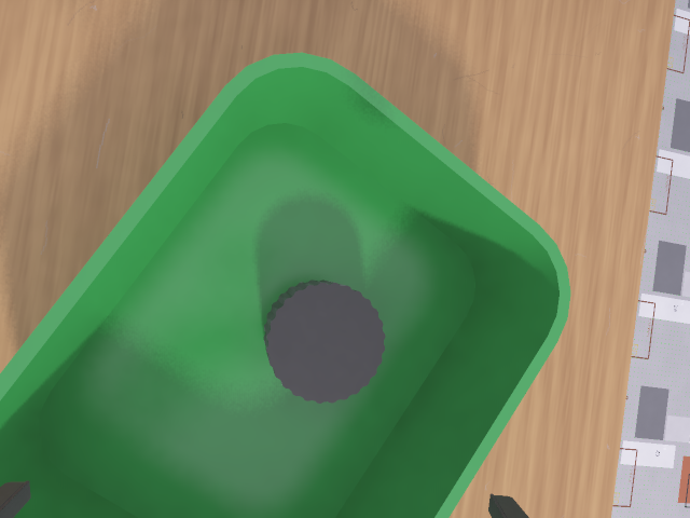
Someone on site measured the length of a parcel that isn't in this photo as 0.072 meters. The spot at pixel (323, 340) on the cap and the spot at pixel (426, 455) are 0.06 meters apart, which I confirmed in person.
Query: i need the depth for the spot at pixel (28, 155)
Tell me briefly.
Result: It's 0.174 meters away.
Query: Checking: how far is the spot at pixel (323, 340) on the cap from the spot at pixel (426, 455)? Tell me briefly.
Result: According to the information above, 0.06 meters.
